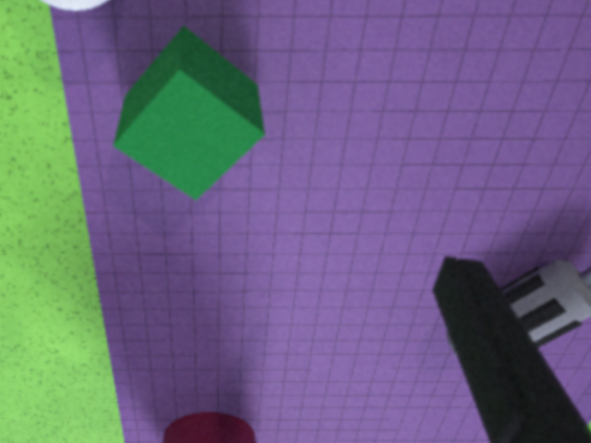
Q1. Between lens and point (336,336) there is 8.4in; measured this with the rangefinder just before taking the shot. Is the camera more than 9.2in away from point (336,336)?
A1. no

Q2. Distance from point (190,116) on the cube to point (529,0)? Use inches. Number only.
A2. 3.3

